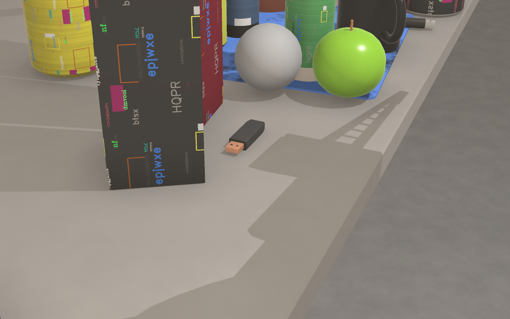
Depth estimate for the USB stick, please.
~63.5 cm
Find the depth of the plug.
~89.8 cm
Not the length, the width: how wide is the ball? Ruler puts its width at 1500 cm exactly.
That 1500 cm doesn't fit this picture. I'd estimate 6.5 cm.
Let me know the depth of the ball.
~69.3 cm
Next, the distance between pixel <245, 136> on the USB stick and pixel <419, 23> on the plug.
~36.6 cm
